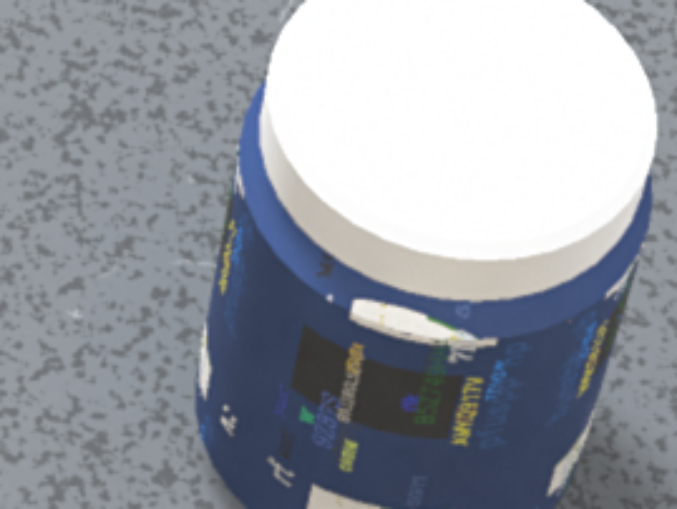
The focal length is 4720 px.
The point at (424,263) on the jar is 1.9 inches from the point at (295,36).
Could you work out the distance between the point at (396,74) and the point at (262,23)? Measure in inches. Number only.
5.3
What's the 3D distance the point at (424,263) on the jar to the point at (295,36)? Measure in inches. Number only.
1.9
